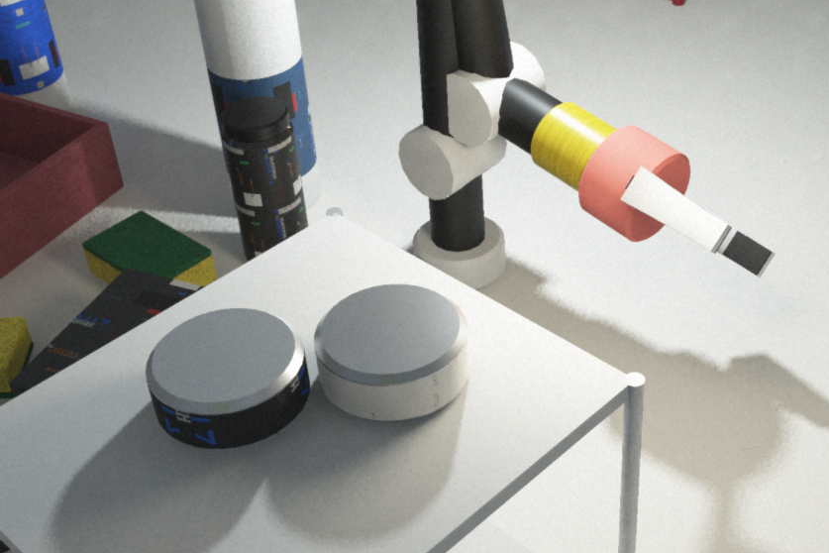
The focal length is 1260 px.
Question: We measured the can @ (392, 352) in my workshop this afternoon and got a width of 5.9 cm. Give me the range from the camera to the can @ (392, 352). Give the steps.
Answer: Physical size = 5.9 cm (given)
Opposite edges: (317, 361), (468, 344)
Size in pixels = sqrt((468 - 317)^2 + (361 - 344)^2) = 152 px
Distance from the camera = focal length * physical size / size in pixels = 1260 * 5.9 / 152 = 48.9 cm
